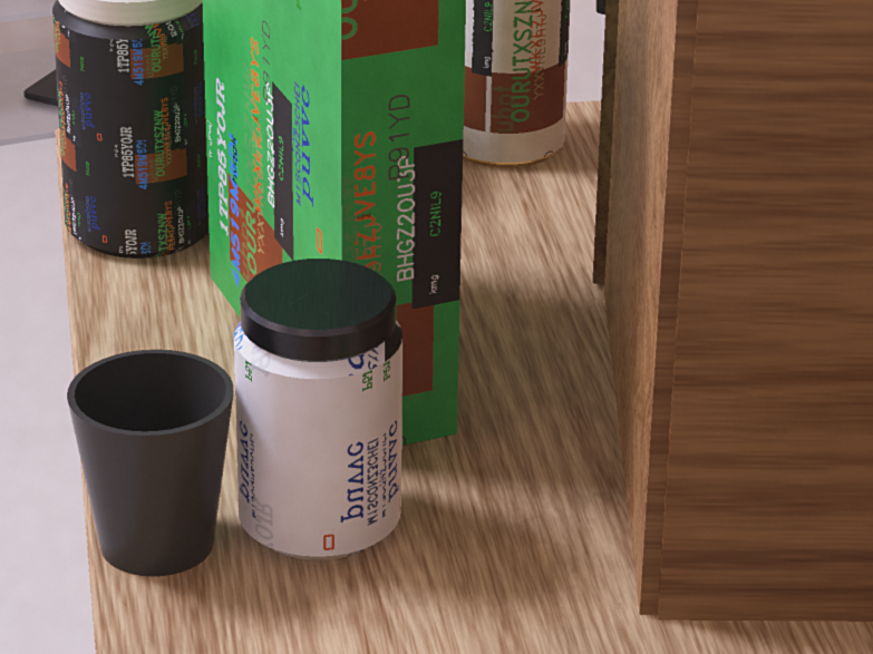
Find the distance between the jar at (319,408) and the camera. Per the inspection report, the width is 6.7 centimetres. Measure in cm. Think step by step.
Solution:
Real size = 6.7 cm (from the question)
Edges: (236, 409), (401, 409)
Apparent size = 401 - 236 = 165 px
Focal length ≈ 2750 px
Depth = focal length × real size / apparent size = 2750 × 6.7 / 165 = 111.7 cm
